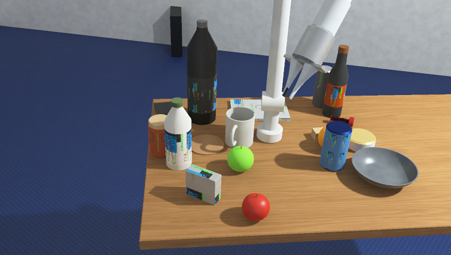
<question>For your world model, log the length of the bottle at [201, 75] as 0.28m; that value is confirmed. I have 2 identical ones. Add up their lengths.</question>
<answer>0.56m.</answer>
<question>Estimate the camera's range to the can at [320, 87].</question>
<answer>Approx. 1.23m.</answer>
